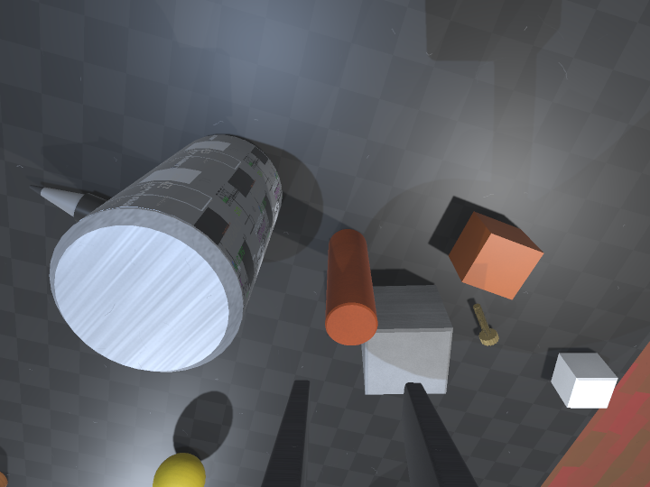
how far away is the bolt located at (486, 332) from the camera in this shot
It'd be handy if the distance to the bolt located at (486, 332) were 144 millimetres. 282 millimetres
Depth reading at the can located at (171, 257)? 134 millimetres
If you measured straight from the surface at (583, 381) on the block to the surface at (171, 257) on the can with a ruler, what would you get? 271 millimetres
